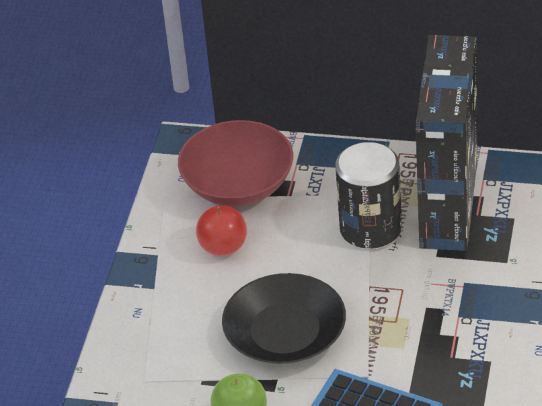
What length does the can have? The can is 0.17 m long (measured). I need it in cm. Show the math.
Physical size ≈ 17.0 cm (as stated)
So the length is 17.0 cm.
